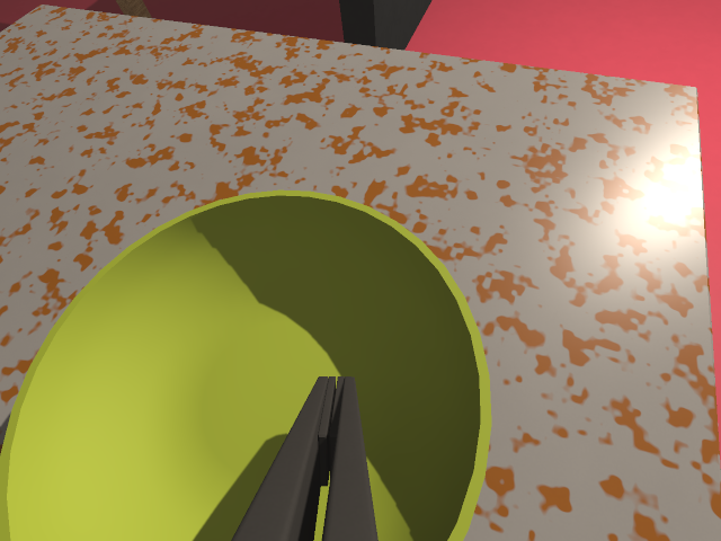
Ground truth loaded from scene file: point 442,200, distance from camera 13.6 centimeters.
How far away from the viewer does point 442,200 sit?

Relative to the camera, point 442,200 sits at a depth of 13.6 centimeters.

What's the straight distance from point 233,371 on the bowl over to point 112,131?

Measured in 3D, the distance from point 233,371 on the bowl to point 112,131 is 14.6 centimeters.

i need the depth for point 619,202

Point 619,202 has a depth from the camera of 12.8 centimeters.

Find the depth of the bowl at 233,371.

The bowl at 233,371 is at a depth of 10.8 centimeters.

